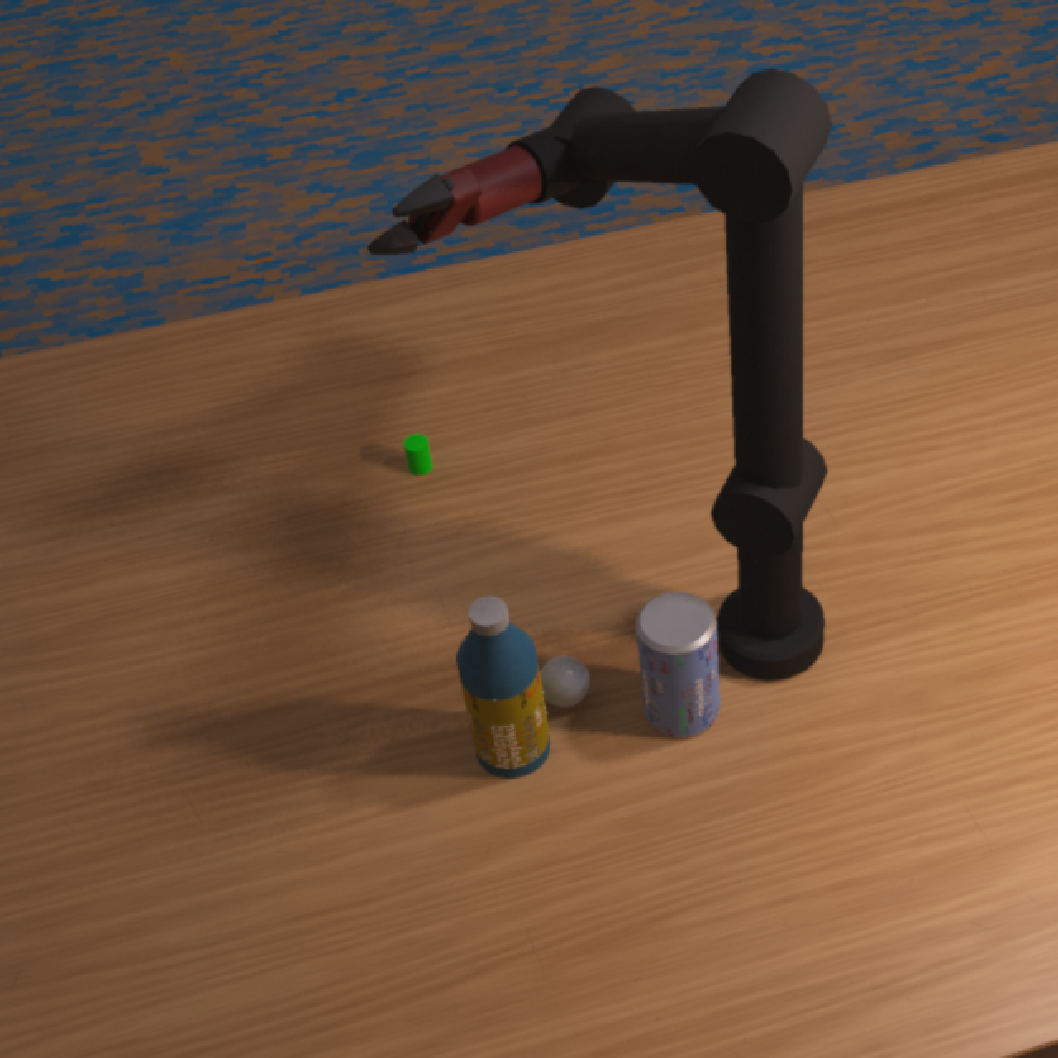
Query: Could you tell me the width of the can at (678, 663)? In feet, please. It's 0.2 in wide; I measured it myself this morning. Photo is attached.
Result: That 0.2 in doesn't fit this picture. I'd estimate 0.2 ft.
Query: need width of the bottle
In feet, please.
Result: It's about 0.2 ft across.
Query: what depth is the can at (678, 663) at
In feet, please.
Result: That's 4.8 ft.
